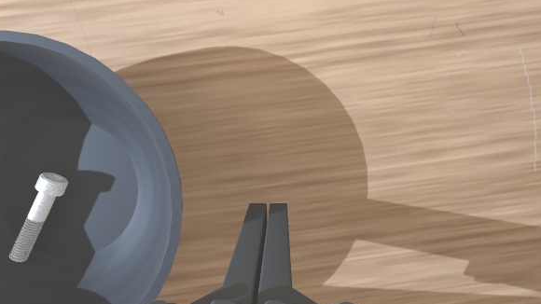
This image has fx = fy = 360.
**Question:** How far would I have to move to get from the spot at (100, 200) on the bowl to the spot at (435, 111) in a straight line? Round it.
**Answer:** 13 centimetres

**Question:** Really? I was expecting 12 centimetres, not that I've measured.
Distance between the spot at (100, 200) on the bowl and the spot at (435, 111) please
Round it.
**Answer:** 13 centimetres

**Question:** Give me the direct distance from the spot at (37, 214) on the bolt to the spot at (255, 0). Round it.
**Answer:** 11 centimetres

